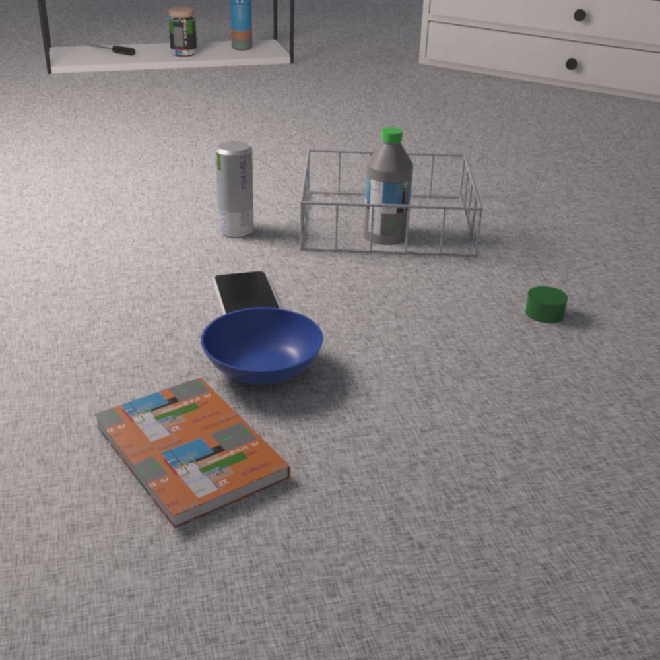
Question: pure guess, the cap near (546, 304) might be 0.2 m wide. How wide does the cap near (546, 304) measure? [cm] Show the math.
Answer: Distance ≈ 108.9 cm
Edges: (527, 301), (566, 308)
Size in pixels = √((566 − 527)² + (308 − 301)²) = 40 px
Focal length ≈ 860 px
Real size = distance × size in pixels ÷ focal length = 108.9 × 40 ÷ 860 = 5.1 cm
